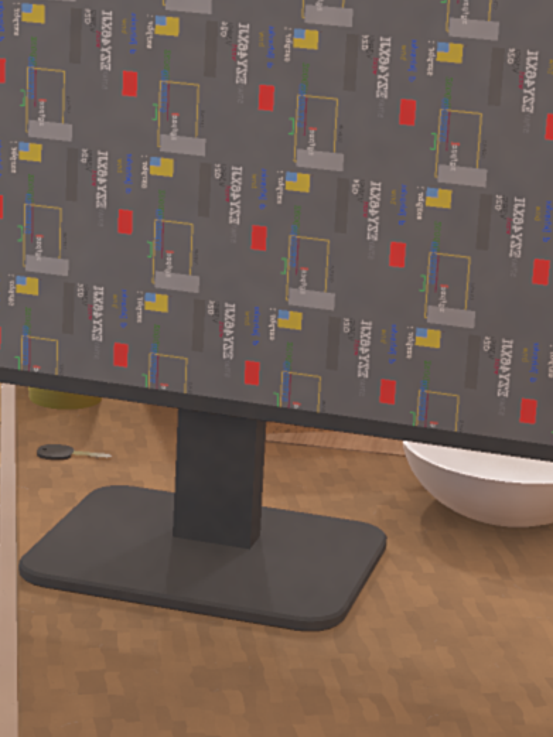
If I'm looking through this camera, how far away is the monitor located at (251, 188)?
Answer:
121.8cm
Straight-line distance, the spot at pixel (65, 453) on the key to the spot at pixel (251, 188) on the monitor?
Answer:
34.6cm
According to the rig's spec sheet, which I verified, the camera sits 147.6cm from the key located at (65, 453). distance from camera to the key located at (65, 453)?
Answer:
147.6cm
